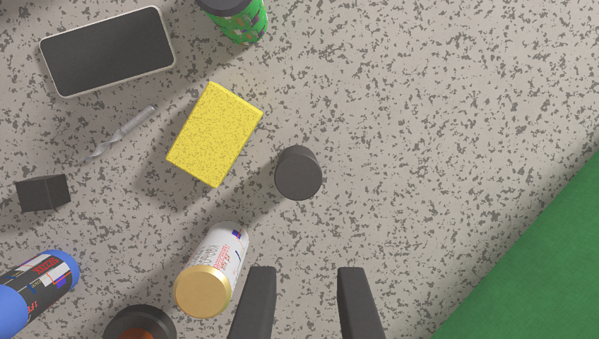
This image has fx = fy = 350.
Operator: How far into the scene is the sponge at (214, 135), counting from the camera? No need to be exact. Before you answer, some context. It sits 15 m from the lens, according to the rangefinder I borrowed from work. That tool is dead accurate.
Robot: Roughly 15 inches. The 15 m figure must have the wrong number or unit.
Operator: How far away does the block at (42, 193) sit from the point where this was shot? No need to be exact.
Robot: 15 inches
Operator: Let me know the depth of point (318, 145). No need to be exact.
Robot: 17 inches
